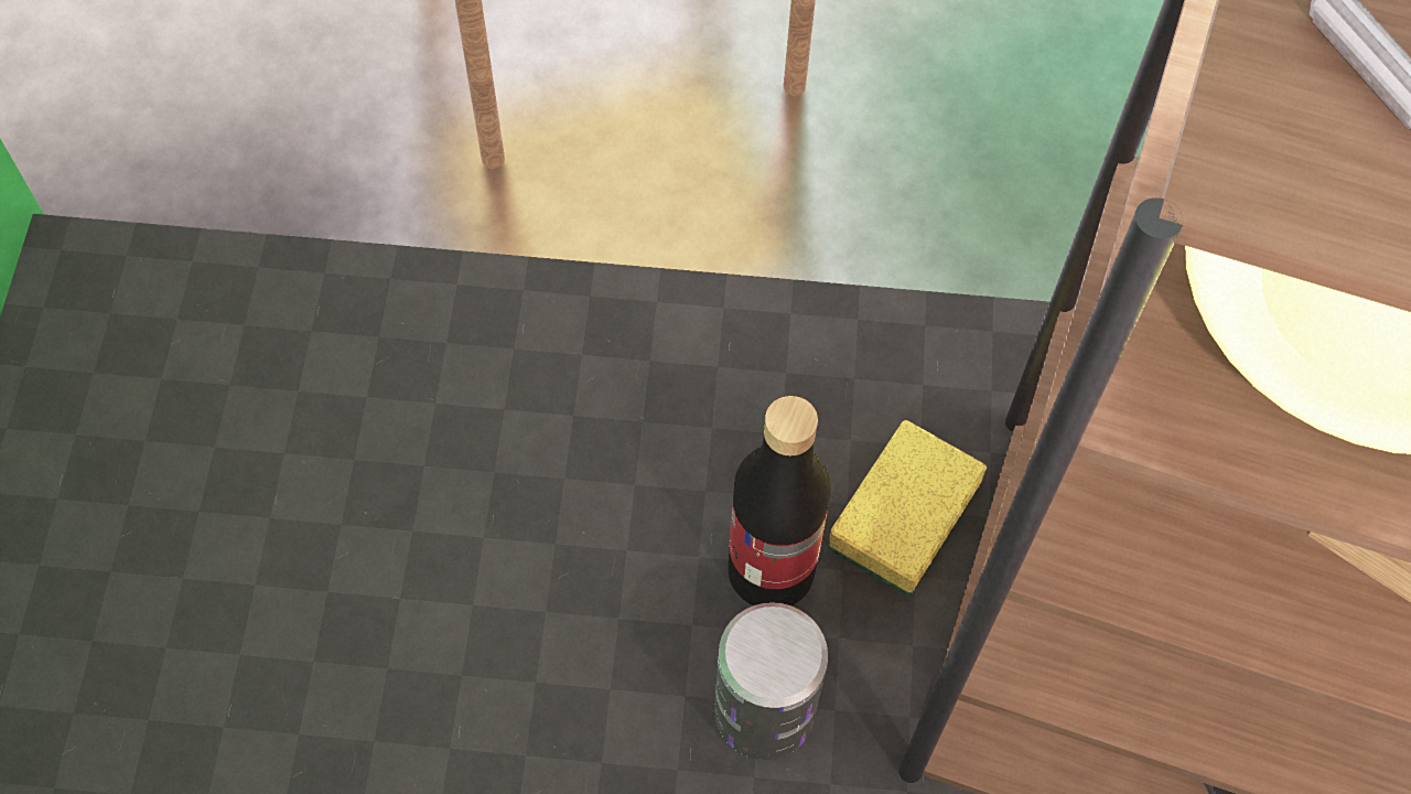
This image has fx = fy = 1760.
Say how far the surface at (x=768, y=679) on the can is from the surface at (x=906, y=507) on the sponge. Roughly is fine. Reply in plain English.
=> Roughly 0.2 m in a straight line.
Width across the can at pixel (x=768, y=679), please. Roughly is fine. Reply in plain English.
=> About 0.06 m.
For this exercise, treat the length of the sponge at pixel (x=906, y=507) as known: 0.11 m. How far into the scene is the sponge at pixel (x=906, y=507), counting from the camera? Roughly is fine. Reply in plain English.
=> 1.23 m from the camera.
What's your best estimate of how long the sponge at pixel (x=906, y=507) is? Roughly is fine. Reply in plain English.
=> According to the information above, 0.11 m.
